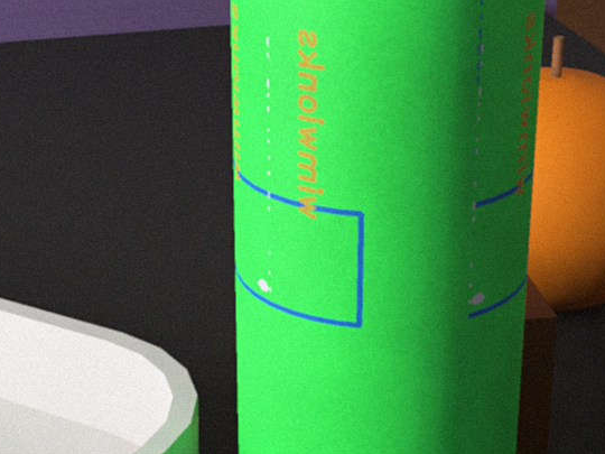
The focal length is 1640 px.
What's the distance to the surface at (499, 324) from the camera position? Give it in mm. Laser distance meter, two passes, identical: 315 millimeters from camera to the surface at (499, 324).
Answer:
Depth: 315 millimeters.
